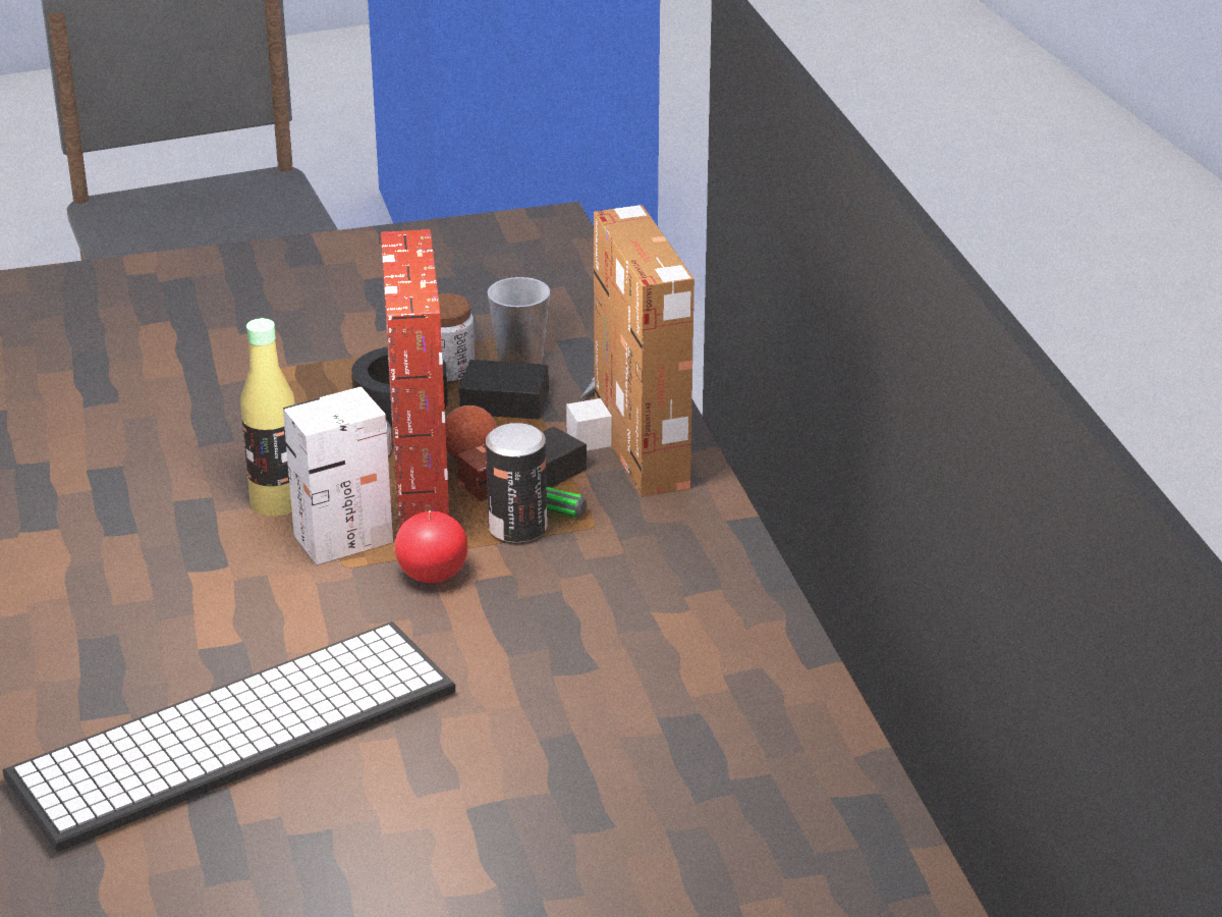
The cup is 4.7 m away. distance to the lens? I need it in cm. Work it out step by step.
Distance ≈ 470.0 cm, as given
No estimate is needed, so the answer is 470.0 cm.
